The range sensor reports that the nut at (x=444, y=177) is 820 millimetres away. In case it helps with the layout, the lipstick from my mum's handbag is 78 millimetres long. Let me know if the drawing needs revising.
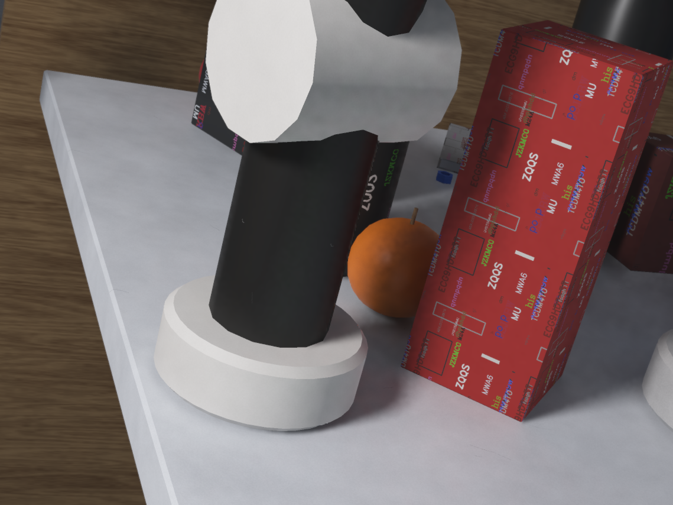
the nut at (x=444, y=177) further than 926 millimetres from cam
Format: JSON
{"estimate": false}
